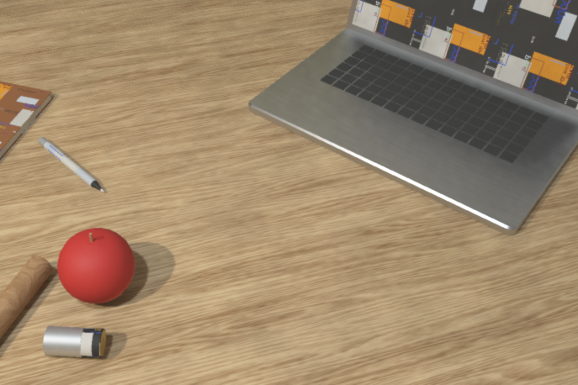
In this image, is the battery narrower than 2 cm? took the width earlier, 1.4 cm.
Yes.
